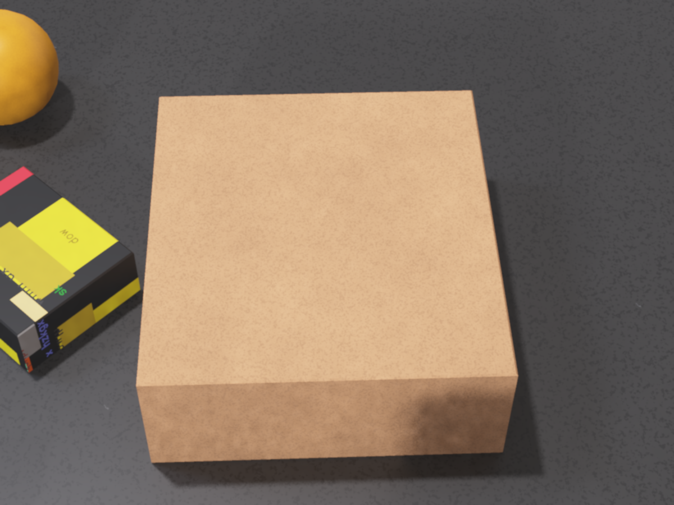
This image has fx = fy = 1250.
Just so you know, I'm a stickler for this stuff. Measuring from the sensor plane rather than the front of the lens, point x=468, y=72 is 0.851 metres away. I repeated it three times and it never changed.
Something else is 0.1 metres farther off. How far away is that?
0.951 metres

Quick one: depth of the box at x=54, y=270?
0.689 metres

